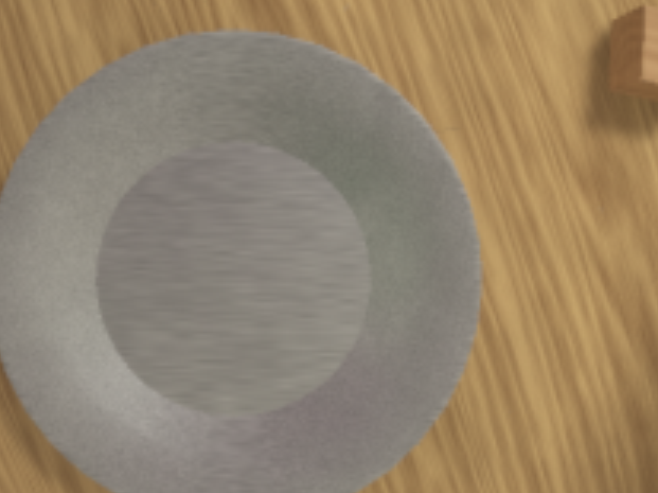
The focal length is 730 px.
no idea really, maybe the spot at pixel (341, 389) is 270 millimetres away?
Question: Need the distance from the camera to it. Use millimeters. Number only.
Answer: 318

